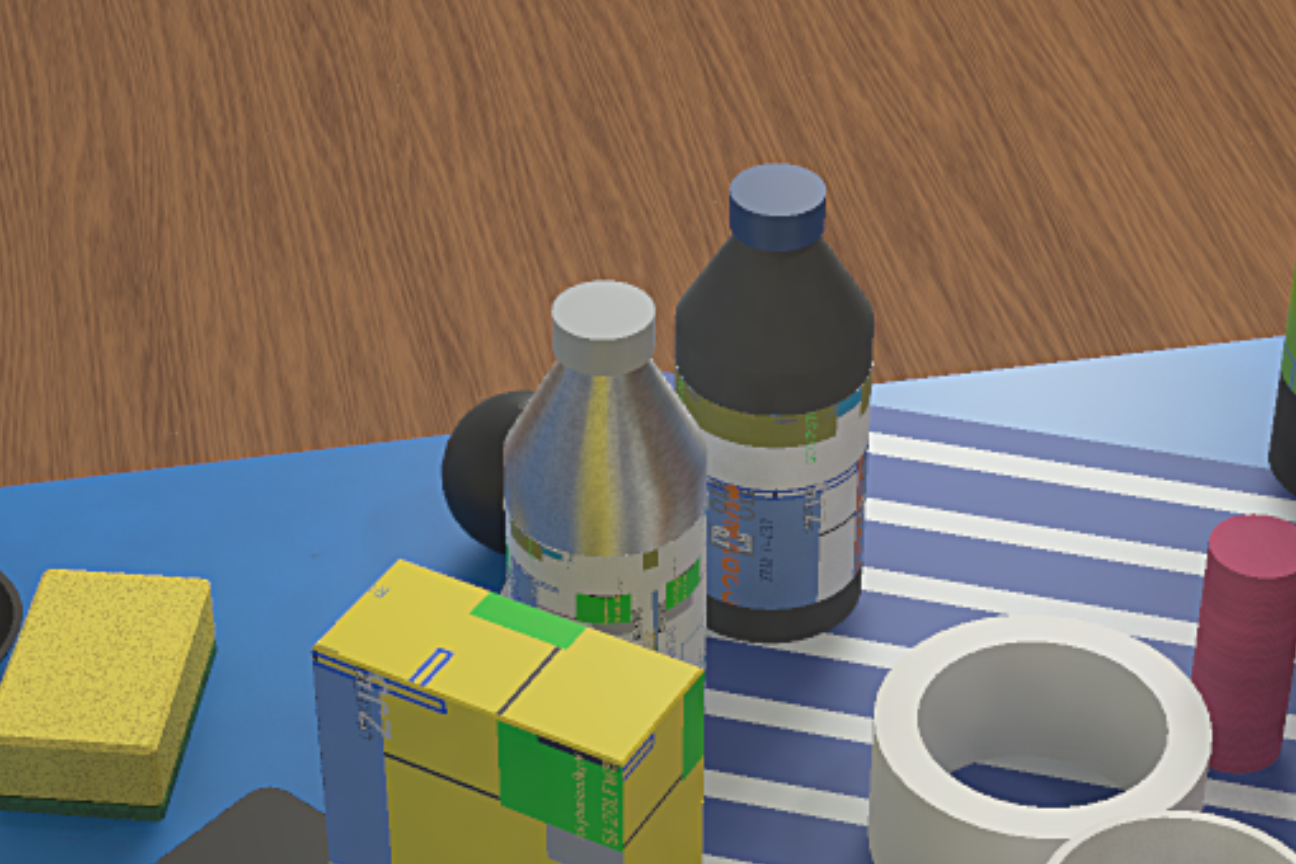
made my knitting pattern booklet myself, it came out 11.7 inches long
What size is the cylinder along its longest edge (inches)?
Approximately 3.4 inches.
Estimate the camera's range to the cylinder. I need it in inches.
Depth: 41.5 inches.
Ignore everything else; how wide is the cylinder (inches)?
1.2 inches or so.
